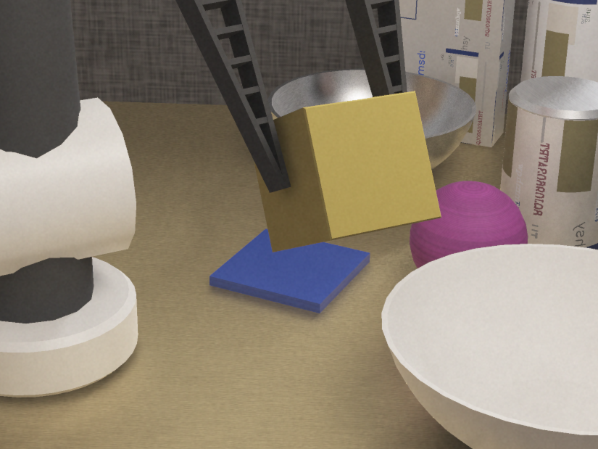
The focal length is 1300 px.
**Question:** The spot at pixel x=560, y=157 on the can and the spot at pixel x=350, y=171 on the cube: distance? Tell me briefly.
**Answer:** 491 mm or so.

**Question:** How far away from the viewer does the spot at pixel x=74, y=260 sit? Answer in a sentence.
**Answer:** That's 714 mm.

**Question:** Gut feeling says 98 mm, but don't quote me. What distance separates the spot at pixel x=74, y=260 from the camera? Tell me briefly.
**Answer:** Approximately 714 mm.

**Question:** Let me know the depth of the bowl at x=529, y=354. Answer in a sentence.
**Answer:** I'd estimate 742 mm.

